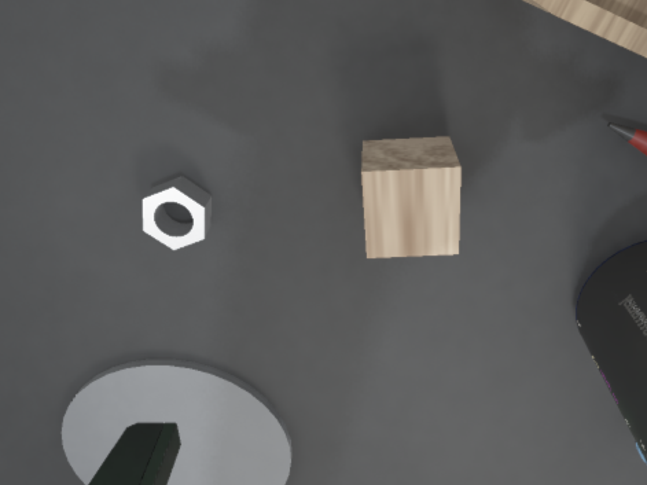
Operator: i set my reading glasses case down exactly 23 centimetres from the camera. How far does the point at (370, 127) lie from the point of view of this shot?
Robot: 18.3 centimetres
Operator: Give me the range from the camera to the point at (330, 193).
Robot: 19.5 centimetres
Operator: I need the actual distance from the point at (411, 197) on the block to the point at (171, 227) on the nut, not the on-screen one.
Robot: 8.3 centimetres
